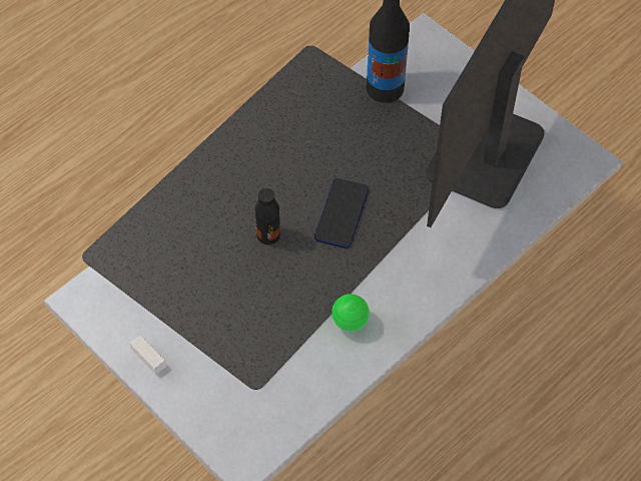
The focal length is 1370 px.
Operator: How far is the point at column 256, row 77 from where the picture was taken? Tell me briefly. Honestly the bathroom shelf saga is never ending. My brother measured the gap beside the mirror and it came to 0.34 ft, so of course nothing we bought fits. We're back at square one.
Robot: Looks like 12 ft.
